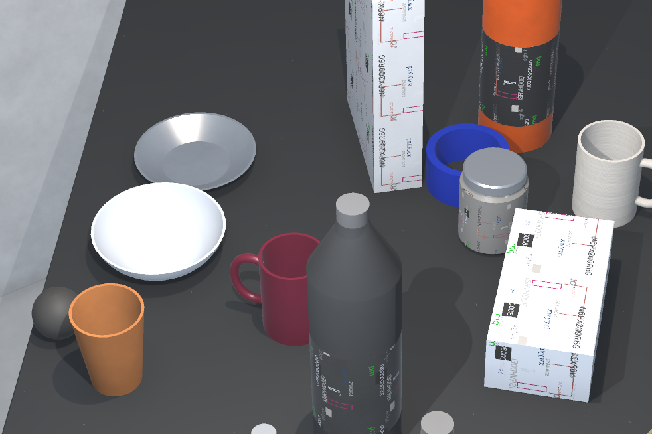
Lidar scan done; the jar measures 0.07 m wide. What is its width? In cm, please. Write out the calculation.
True size = 7.0 cm (your figure)
Answer: 7.0 cm
